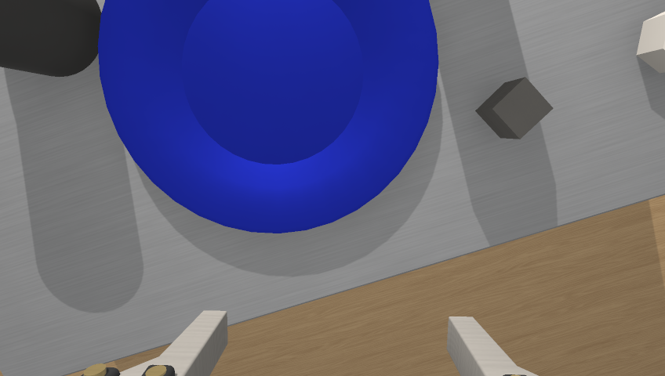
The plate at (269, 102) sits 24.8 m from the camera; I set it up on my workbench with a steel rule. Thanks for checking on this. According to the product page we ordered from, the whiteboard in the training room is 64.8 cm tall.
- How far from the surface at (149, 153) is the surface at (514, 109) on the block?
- approx. 24.9 cm
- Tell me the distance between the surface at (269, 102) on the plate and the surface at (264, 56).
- approx. 3.1 cm
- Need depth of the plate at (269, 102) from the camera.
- Roughly 24.8 cm. The 24.8 m figure must have the wrong number or unit.
